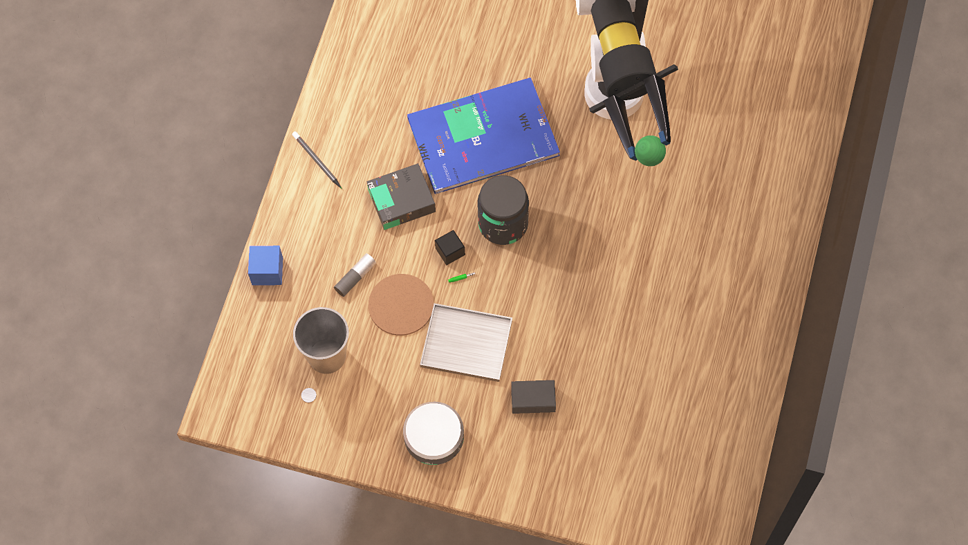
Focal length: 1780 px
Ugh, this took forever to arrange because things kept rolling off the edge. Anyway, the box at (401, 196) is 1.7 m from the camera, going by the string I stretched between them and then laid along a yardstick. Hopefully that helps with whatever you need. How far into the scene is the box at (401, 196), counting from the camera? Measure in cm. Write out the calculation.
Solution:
Depth = 170.0 cm (as stated)
There's nothing to calculate: the depth is 170.0 cm.
